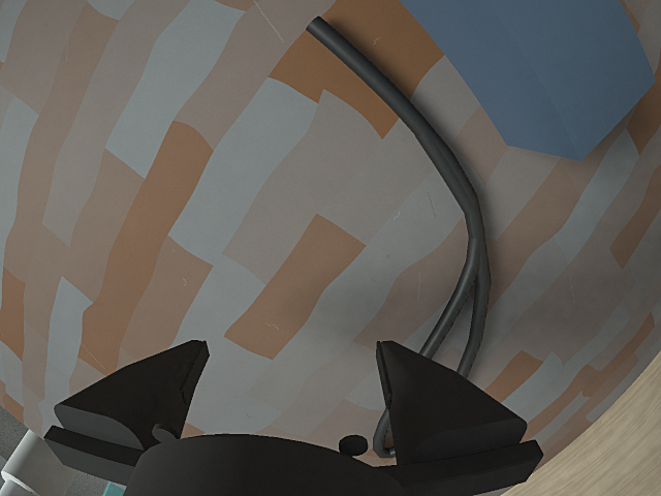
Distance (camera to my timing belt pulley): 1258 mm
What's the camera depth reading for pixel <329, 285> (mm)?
133 mm
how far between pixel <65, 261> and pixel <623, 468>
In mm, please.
642 mm
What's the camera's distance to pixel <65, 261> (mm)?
125 mm
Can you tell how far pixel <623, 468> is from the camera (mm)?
271 mm
